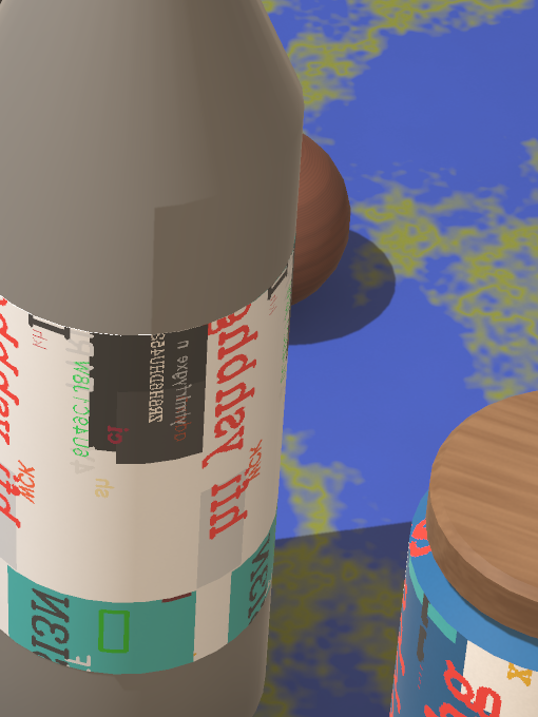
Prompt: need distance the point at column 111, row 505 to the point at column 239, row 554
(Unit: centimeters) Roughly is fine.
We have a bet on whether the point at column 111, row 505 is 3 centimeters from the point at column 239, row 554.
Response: 4 centimeters

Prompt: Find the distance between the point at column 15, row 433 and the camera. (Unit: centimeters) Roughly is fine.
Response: 67 centimeters

